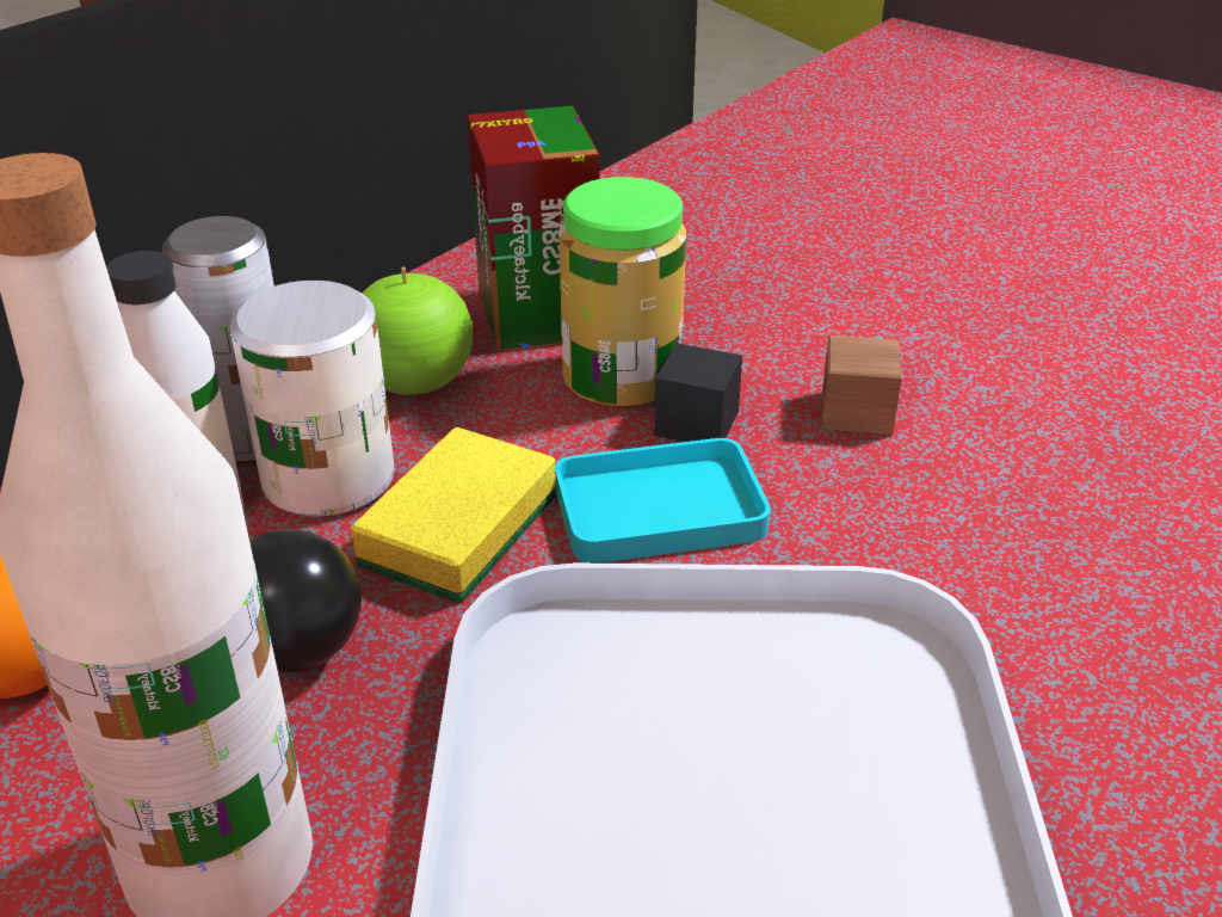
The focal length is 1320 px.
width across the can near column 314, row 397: 0.071 metres.
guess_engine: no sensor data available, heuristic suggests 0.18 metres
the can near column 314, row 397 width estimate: 0.071 metres.
